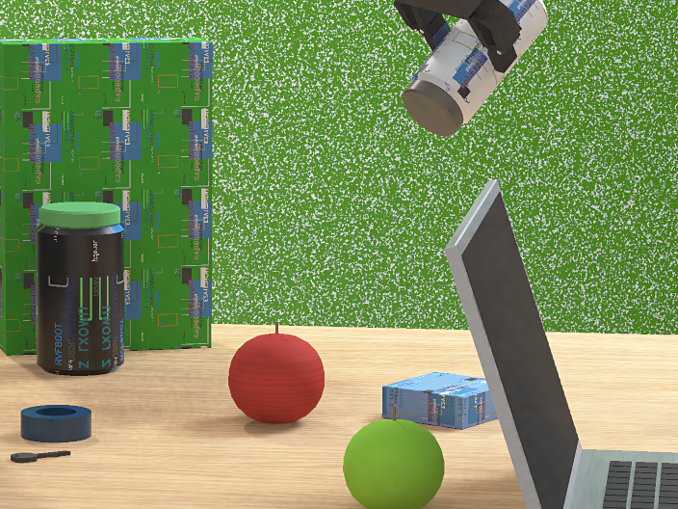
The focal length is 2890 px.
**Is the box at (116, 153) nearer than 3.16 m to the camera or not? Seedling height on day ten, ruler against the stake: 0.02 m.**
yes

